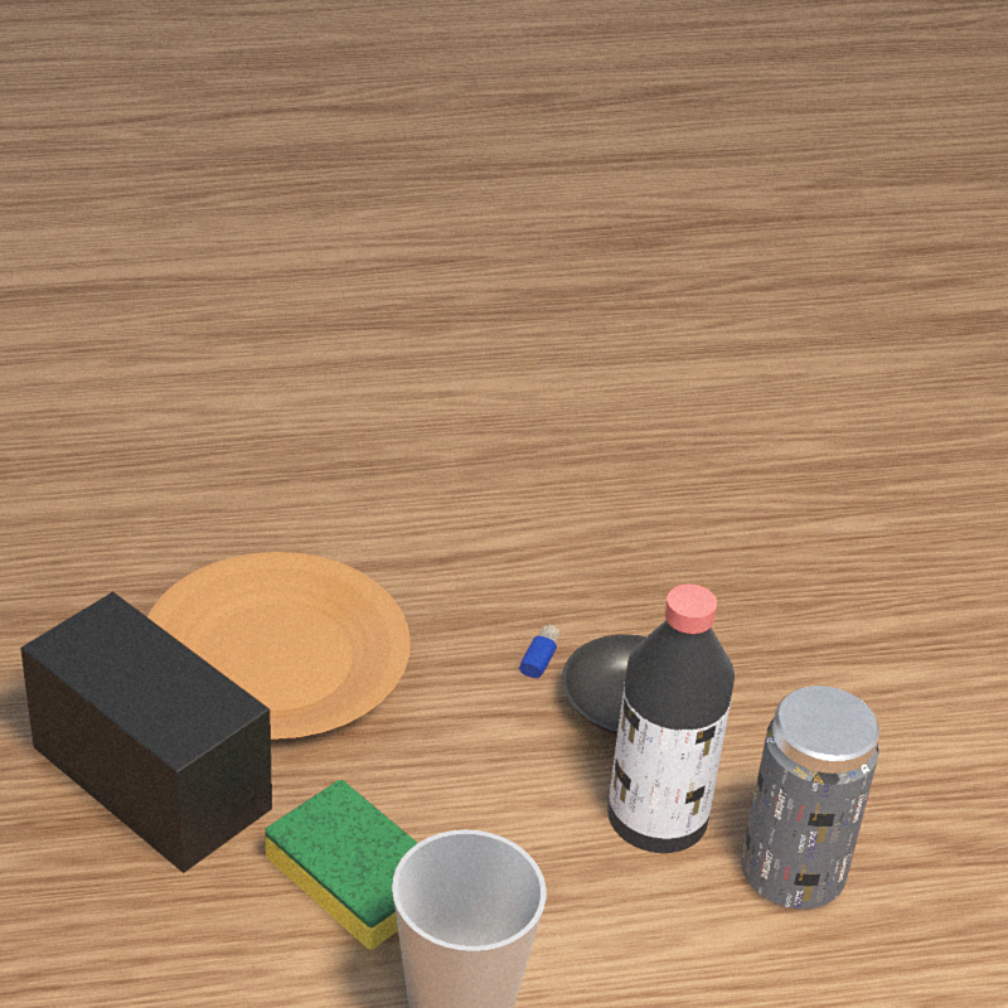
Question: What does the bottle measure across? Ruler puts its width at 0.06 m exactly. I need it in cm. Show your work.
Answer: Actual size ≈ 6.0 cm (as stated)
Answer: 6.0 cm
